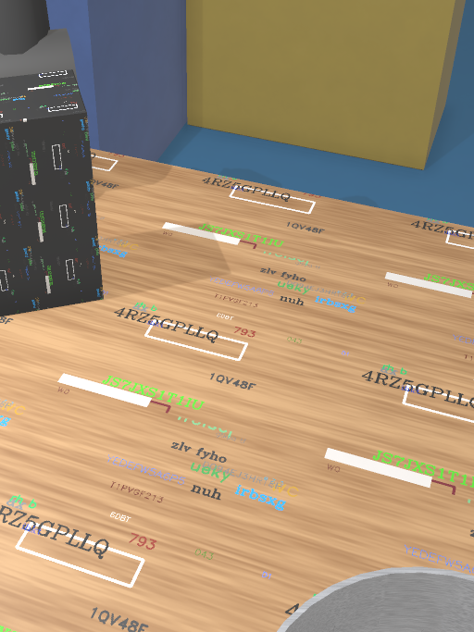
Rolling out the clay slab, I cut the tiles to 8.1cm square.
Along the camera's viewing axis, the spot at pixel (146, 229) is 78.5cm out.
